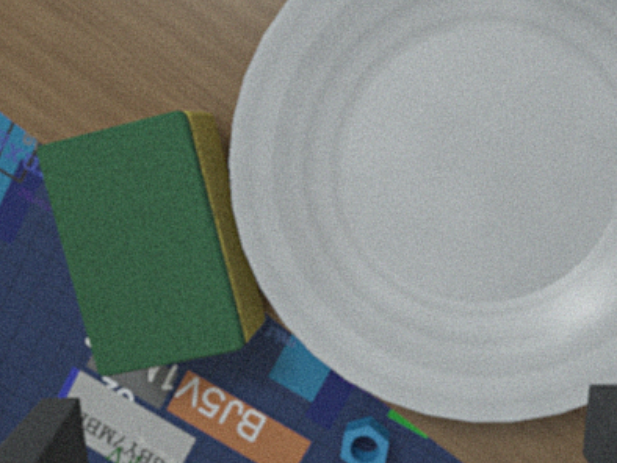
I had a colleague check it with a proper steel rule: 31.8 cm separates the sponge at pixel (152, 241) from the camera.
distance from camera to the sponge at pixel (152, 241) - 31.8 cm.
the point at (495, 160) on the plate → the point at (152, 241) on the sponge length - 16.7 cm.
